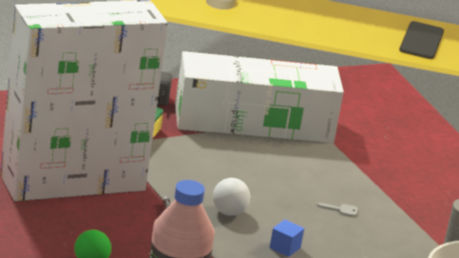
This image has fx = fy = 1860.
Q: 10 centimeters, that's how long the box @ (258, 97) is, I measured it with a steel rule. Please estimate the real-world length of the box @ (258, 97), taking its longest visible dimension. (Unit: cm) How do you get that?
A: Actual size ≈ 10.0 cm (given)
Answer: 10.0 cm
